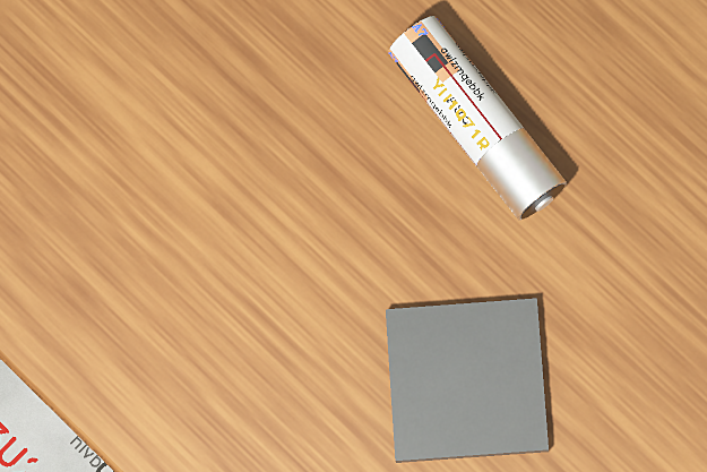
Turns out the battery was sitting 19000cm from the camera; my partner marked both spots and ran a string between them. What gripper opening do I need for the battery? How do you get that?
19000cm can't be right, so I'll go by the picture.
Depth ≈ 78.5 cm
Edge pixels: (453, 136), (500, 99)
Span in pixels = √((500 - 453)² + (136 - 99)²) = 60 px
Focal length ≈ 2640 px
Physical span = depth · span in pixels / focal length = 78.5 · 60 / 2640 = 1.8 cm
